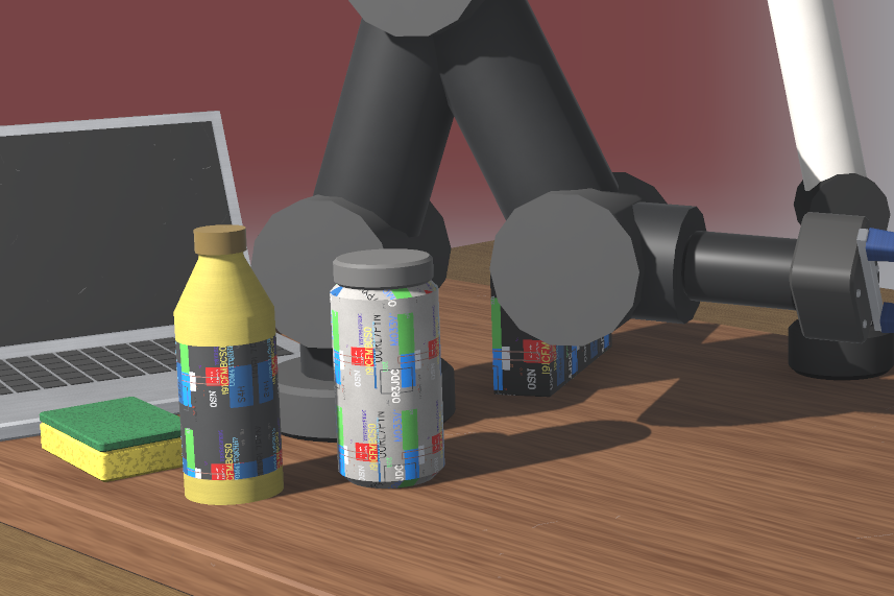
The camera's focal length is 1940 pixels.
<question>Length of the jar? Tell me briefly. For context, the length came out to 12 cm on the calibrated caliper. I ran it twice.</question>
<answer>You said it's 12 cm.</answer>
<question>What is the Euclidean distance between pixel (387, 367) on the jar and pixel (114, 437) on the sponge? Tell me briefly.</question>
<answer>I get 16 cm.</answer>
